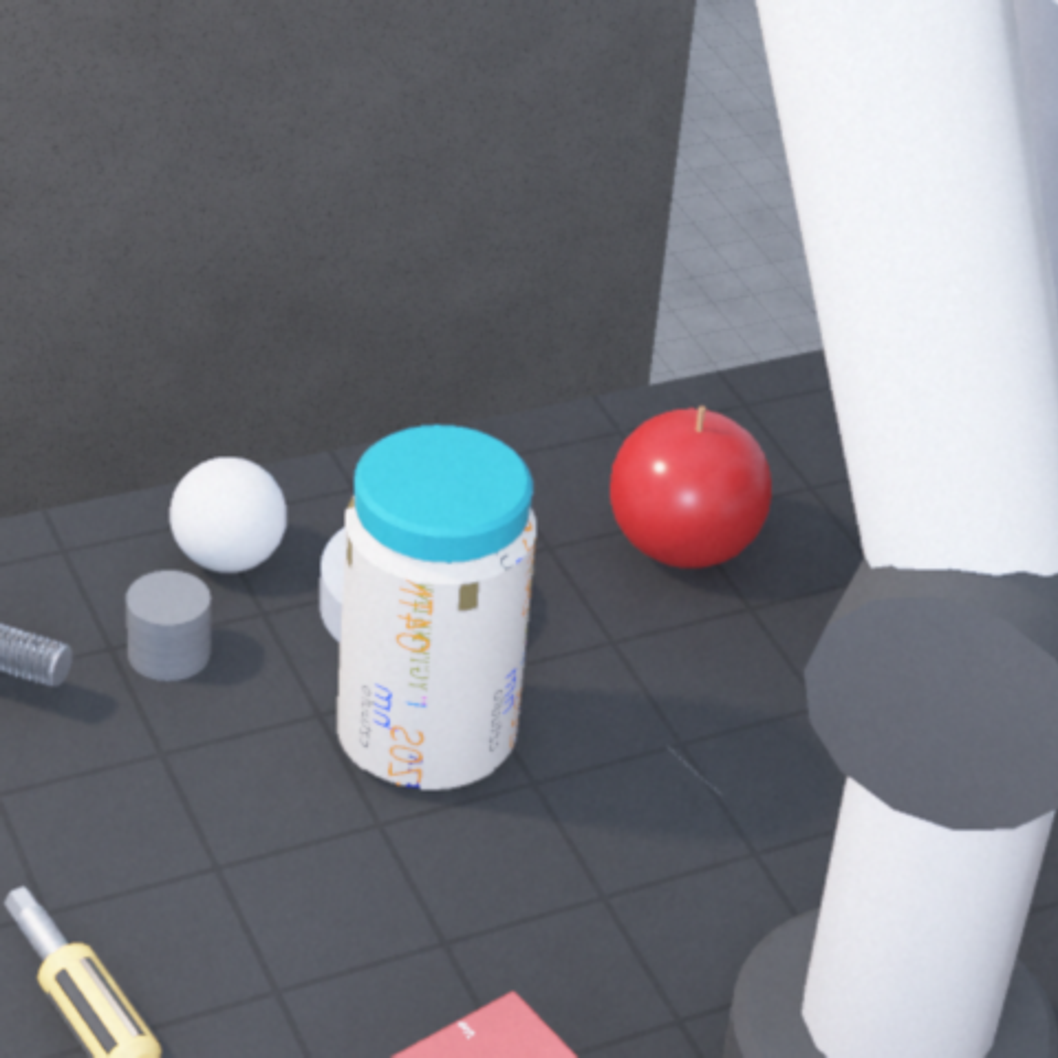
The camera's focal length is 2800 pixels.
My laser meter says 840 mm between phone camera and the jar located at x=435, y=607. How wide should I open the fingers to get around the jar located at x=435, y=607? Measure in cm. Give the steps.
Distance ≈ 84.0 cm (given)
Edges: (343, 601), (528, 613)
Size in the image = √((528 - 343)² + (613 - 601)²) = 185 px
Physical size = distance × size in the image / focal length = 84.0 × 185 / 2800 = 5.5 cm
